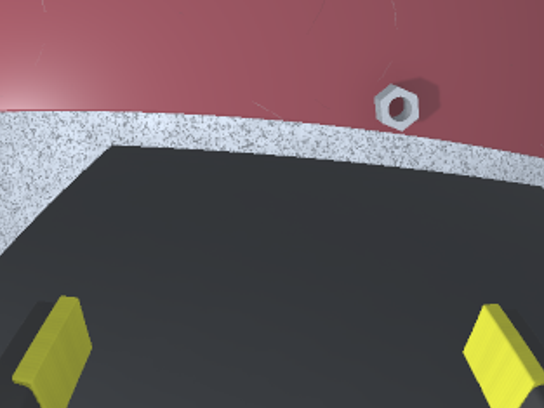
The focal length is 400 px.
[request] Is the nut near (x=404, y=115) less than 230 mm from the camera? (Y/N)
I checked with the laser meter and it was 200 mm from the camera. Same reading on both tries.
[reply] Y
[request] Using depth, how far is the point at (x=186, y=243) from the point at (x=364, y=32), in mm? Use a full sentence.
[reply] The straight-line distance between the point at (x=186, y=243) and the point at (x=364, y=32) is 394 mm.
